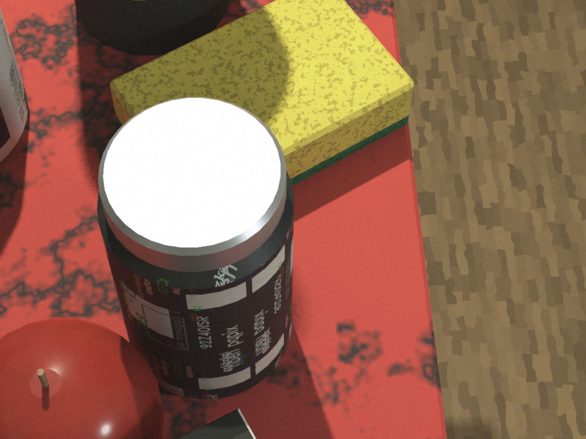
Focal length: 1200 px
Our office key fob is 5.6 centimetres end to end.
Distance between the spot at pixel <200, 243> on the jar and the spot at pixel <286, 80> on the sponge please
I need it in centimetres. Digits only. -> 16.4
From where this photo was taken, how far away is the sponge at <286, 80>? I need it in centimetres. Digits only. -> 52.5
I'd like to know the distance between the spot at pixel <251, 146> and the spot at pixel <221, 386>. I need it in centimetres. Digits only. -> 11.4
